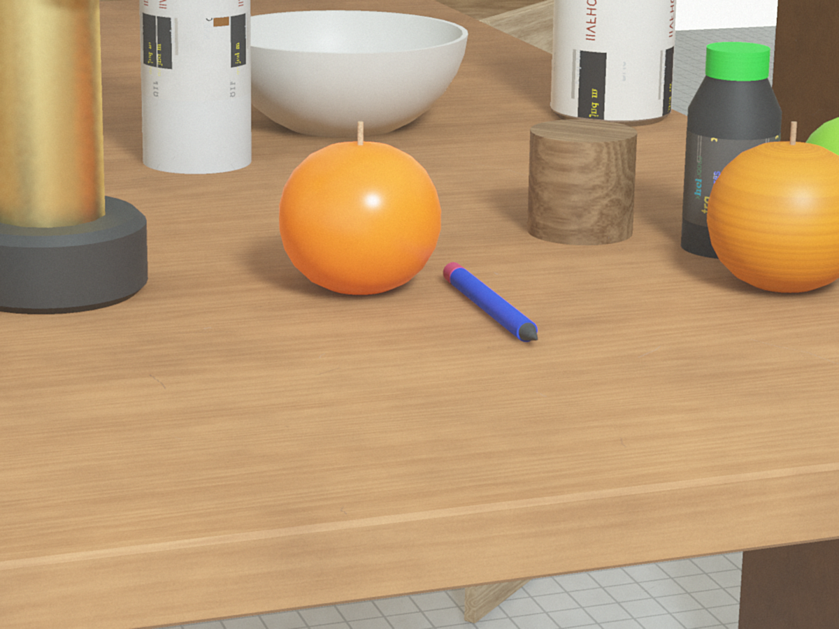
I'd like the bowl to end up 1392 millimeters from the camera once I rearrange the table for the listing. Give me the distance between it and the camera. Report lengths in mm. 1243 millimeters
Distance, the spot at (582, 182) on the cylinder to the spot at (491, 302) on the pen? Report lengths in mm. 135 millimeters
